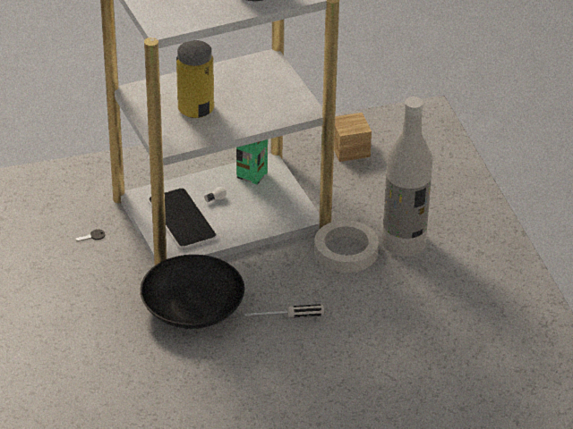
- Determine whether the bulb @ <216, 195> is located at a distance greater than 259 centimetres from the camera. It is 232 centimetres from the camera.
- no
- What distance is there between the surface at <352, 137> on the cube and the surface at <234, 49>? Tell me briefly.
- 121 centimetres
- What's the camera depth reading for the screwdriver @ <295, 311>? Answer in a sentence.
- That's 217 centimetres.
